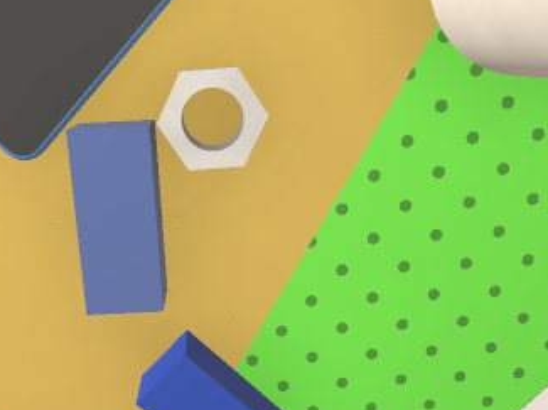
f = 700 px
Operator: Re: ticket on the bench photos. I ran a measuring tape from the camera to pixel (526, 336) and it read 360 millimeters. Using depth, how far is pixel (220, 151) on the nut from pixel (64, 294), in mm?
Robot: 108 millimeters.
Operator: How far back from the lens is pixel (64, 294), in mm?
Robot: 334 millimeters.
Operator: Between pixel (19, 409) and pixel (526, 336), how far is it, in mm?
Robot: 263 millimeters.
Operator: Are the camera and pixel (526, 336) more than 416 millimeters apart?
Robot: No.
